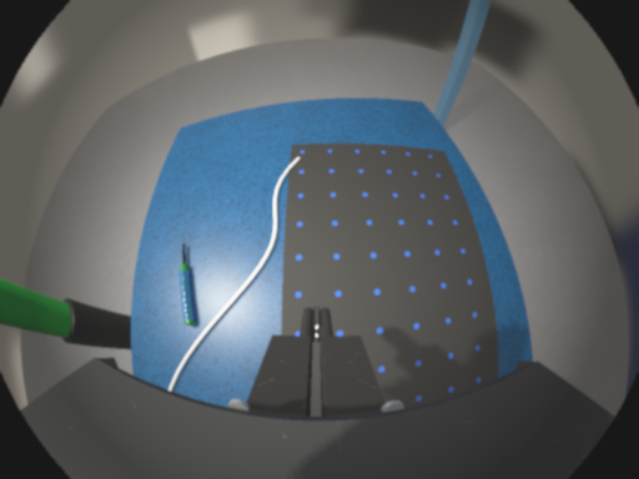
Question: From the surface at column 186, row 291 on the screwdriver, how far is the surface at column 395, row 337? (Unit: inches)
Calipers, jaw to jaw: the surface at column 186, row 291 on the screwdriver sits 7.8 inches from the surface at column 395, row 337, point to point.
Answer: 7.8 inches

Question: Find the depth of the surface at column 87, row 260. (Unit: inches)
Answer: 32.1 inches

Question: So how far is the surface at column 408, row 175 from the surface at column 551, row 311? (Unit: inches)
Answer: 53 inches

